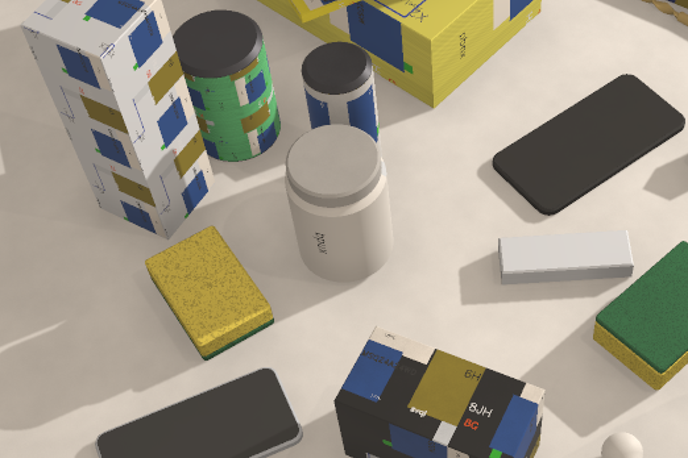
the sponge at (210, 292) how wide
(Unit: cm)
6.4
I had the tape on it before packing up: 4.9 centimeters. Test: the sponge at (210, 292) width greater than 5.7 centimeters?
No.
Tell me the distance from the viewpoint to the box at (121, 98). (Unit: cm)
63.3
